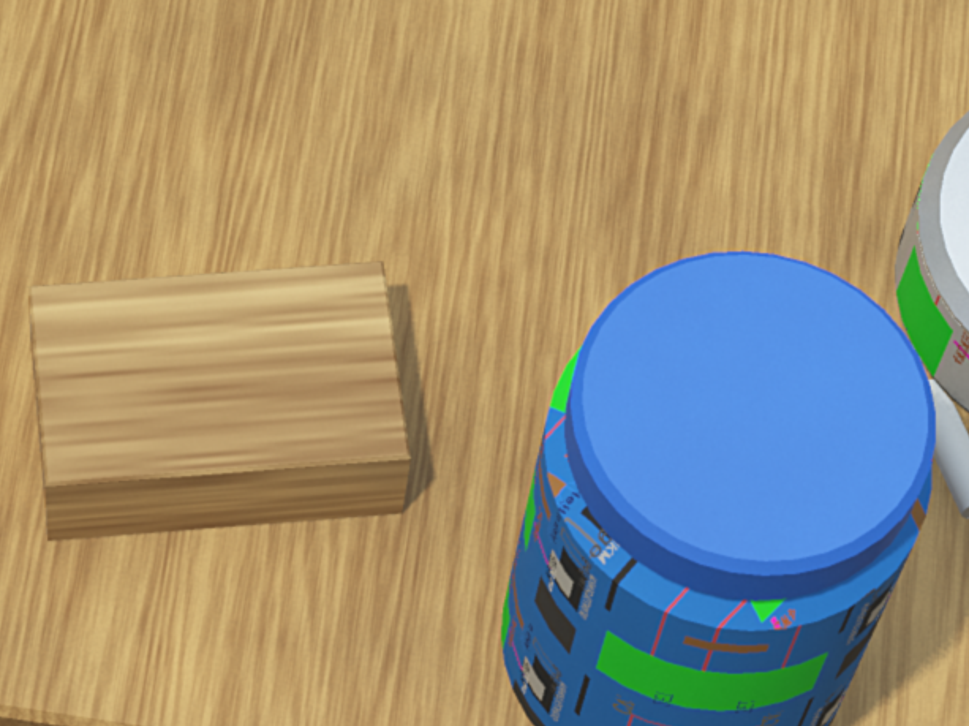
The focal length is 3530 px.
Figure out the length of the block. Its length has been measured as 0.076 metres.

0.076 metres.

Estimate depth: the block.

0.74 metres.

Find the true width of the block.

0.054 metres wide.

